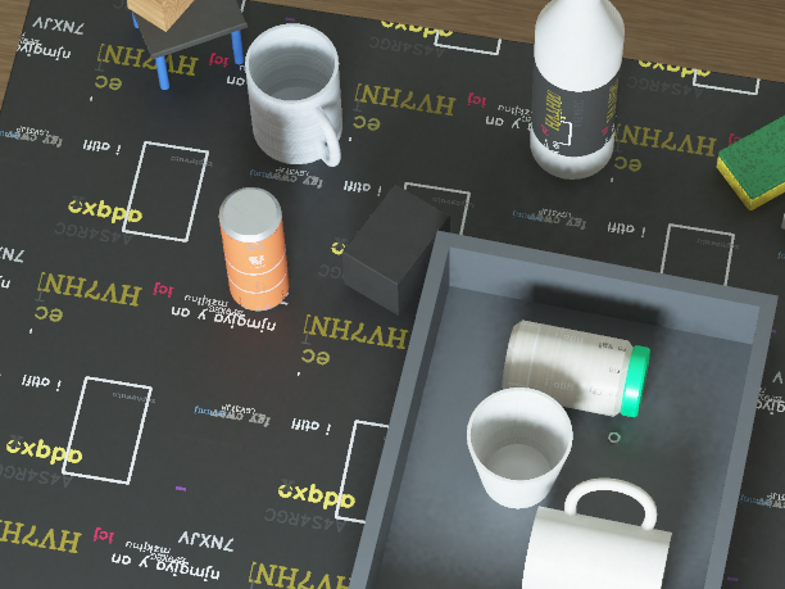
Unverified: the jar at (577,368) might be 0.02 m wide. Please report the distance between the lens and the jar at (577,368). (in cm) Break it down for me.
Real size: about 6.5 cm
Edge pixels: (568, 407), (582, 333)
Size in pixels = sqrt((582 - 568)^2 + (407 - 333)^2) = 75 px
Focal length: about 2970 px
Depth = focal length * real size / size in pixels = 2970 * 6.5 / 75 = 257.4 cm
